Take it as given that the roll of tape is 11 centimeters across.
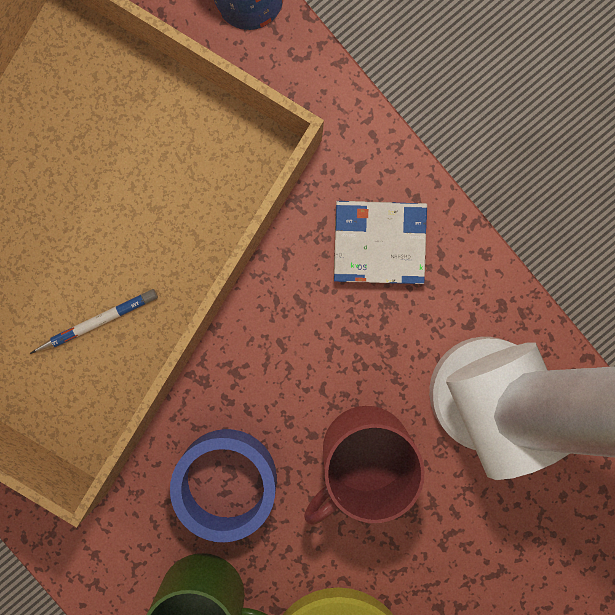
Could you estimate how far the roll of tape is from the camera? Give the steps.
Actual size: about 11.0 cm, as given
Edge pixels: (181, 457), (268, 515)
Apparent size = sqrt((268 - 181)^2 + (515 - 457)^2) = 105 px
Focal length: about 940 px
Distance from the camera = focal length * actual size / apparent size = 940 * 11.0 / 105 = 98.5 cm
